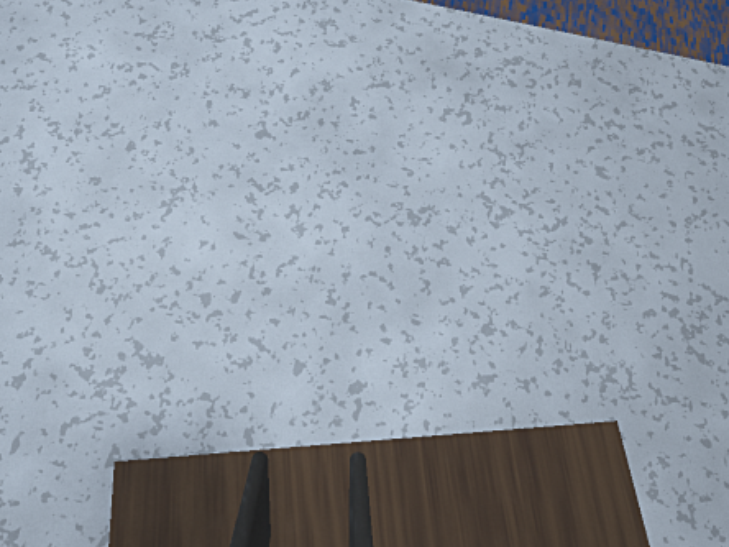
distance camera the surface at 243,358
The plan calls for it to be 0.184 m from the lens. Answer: 0.245 m
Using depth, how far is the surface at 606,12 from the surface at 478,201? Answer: 1.607 m
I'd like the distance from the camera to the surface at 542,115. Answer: 0.319 m
